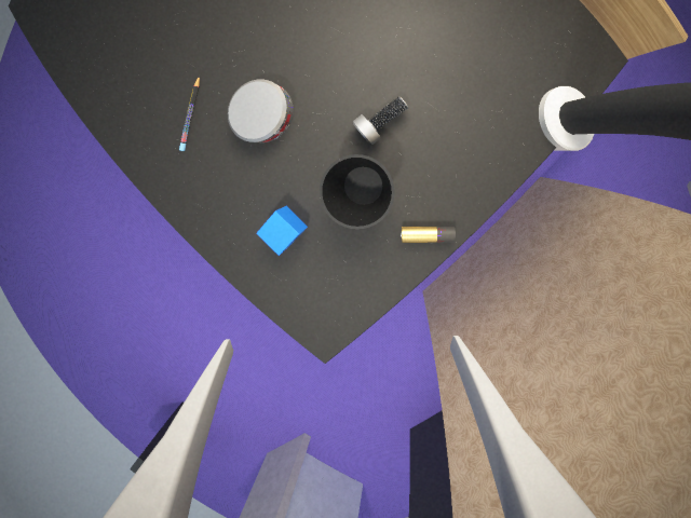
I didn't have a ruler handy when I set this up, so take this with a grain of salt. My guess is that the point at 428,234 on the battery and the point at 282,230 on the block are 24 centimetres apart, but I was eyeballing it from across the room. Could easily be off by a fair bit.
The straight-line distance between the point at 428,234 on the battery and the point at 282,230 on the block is 18.6 centimetres.
